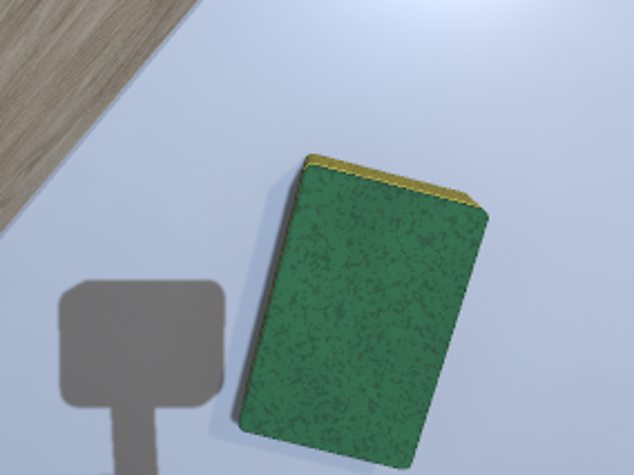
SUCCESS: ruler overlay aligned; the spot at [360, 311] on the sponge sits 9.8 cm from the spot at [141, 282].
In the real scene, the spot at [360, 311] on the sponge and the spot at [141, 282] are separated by 9.8 cm, point to point.
